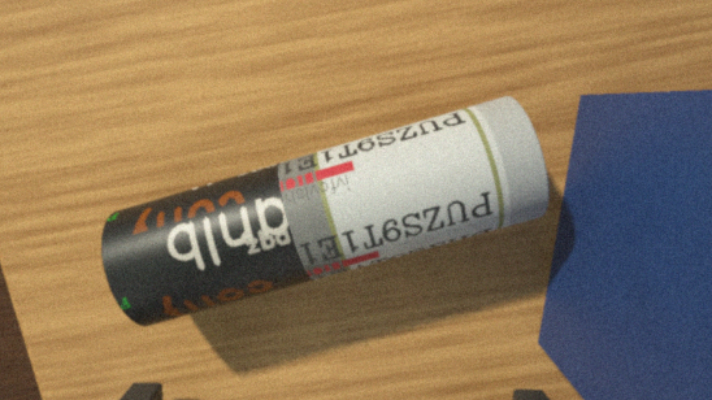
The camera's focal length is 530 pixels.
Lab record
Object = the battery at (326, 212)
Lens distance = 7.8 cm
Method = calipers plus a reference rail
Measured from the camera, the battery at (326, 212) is 7.8 cm away.
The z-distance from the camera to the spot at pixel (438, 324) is 10.3 cm.
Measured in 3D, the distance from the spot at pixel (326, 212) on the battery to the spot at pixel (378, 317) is 3.4 cm.
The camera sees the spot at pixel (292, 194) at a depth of 7.9 cm.
